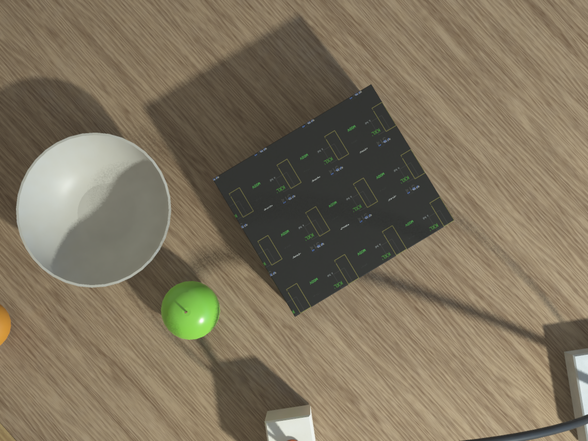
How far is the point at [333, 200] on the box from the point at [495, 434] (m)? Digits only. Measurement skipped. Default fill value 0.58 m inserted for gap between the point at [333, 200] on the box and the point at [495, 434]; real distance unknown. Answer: 0.383
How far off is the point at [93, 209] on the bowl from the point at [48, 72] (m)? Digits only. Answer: 0.196
